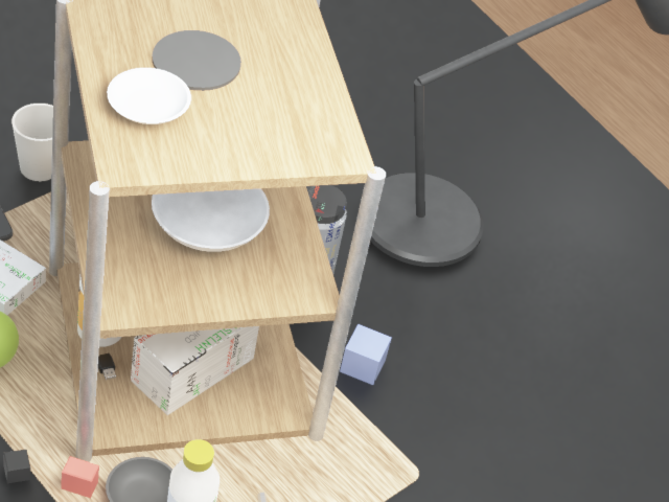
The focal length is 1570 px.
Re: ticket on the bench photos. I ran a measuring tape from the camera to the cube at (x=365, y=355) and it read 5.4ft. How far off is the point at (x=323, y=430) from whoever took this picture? Depth: 5.2ft.
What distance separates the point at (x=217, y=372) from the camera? 5.3ft from the camera.
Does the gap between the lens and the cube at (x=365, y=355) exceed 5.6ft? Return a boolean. False
